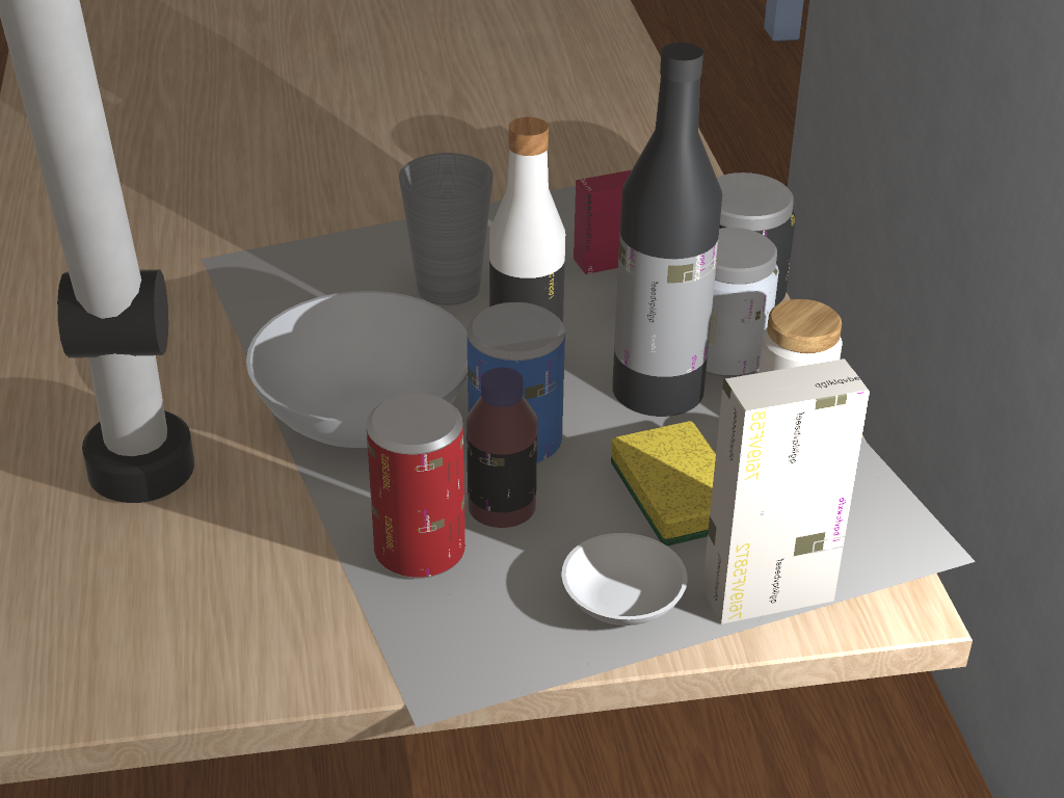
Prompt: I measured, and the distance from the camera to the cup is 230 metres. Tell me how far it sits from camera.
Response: I think there's been a mix-up: it looks like 1.379 metres, not 230 metres.

